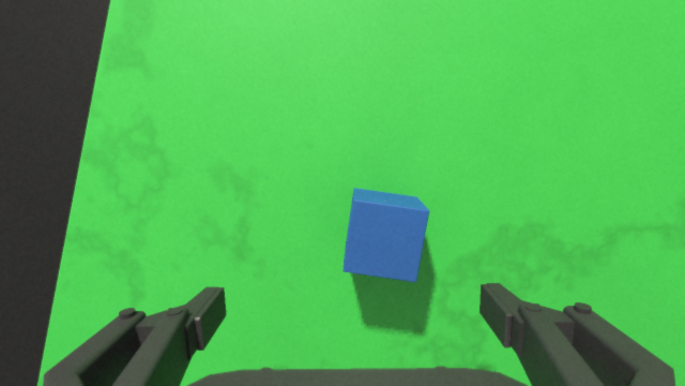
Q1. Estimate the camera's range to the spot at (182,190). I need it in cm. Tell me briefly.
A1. The camera depth at the spot at (182,190) is 18.1 centimetres.

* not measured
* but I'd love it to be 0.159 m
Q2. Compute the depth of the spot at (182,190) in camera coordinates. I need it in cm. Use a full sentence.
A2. Measured from the camera, the spot at (182,190) is 18.1 centimetres away.

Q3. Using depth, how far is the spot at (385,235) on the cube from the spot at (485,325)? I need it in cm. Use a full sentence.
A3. The straight-line distance between the spot at (385,235) on the cube and the spot at (485,325) is 8.7 centimetres.

